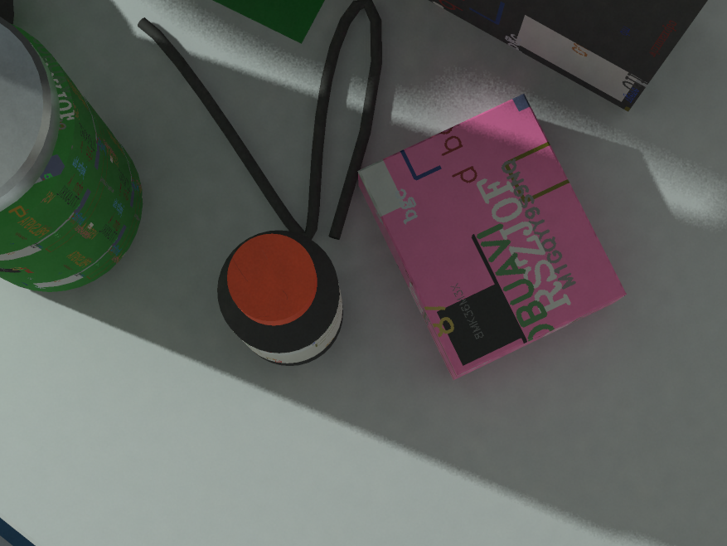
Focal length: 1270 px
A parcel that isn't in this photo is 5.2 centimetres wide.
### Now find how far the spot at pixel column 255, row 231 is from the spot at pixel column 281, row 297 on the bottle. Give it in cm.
Roughly 11 centimetres

